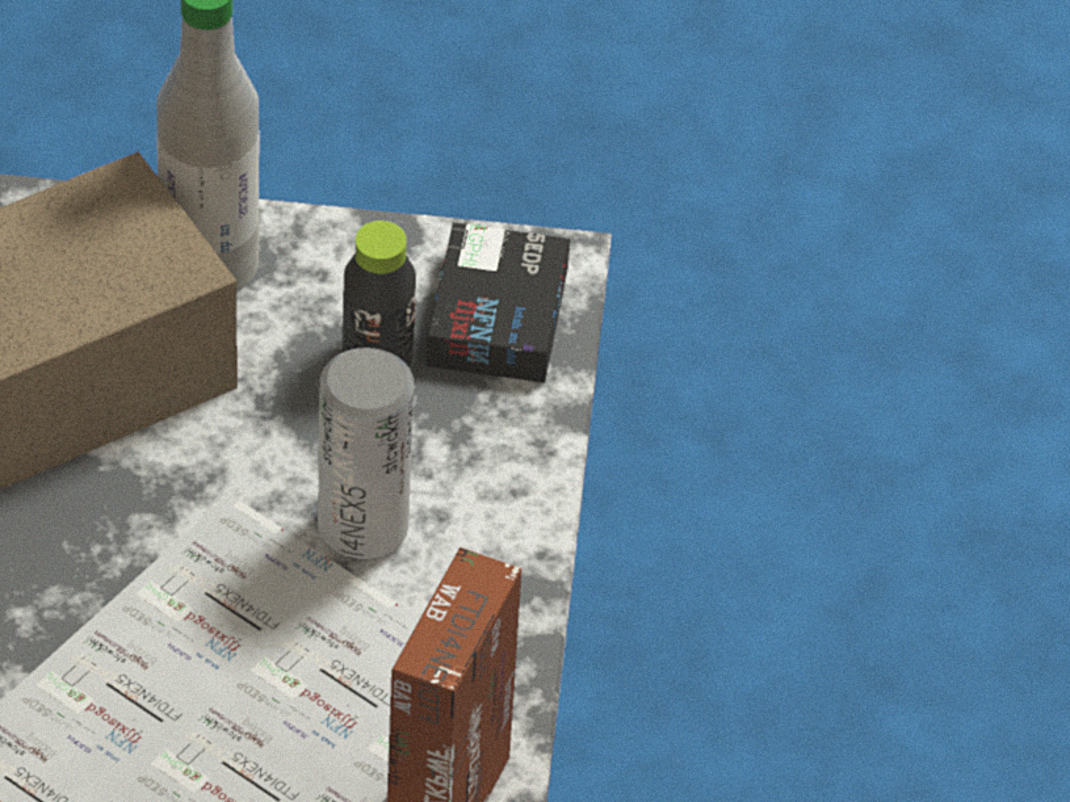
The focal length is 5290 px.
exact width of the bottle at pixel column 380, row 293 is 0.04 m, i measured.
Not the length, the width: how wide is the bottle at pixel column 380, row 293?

0.04 m.

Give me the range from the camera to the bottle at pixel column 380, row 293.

2.93 m.

